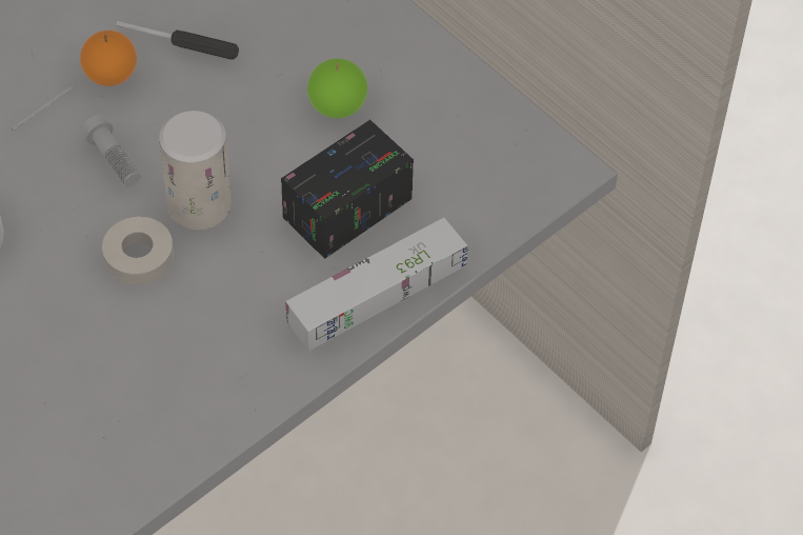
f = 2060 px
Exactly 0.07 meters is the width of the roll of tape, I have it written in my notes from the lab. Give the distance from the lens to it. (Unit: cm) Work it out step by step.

Real span ≈ 7.0 cm (from the question)
Edges: (102, 250), (173, 250)
Span in the image = 173 − 102 = 71 px
Depth = focal length × real span / span in the image = 2060 × 7.0 / 71 = 203.1 cm
